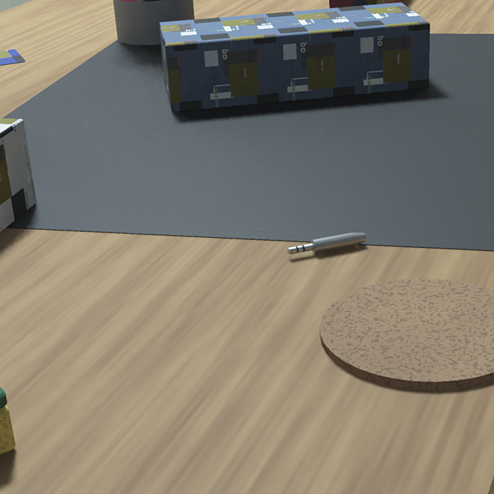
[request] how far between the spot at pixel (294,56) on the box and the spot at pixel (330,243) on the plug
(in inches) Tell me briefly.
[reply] Roughly 11.1 inches in a straight line.
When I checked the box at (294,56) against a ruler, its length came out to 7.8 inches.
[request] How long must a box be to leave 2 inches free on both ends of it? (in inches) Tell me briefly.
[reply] That would be 11.8 inches.
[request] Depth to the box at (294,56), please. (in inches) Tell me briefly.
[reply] It's 30.2 inches away.
